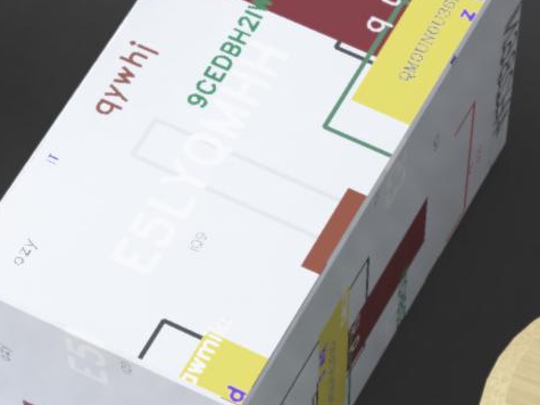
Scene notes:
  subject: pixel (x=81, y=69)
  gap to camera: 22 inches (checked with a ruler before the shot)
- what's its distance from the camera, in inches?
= 22
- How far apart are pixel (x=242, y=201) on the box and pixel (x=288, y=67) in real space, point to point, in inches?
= 1.1
